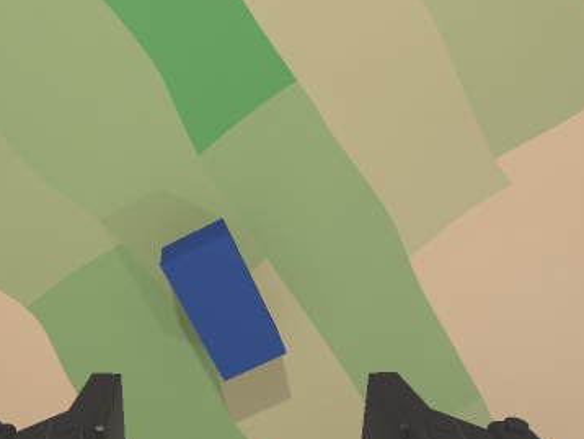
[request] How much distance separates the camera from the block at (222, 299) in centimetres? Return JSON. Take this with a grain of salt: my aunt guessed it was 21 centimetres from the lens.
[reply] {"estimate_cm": 22.2}
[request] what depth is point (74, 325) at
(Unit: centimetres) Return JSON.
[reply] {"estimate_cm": 23.8}
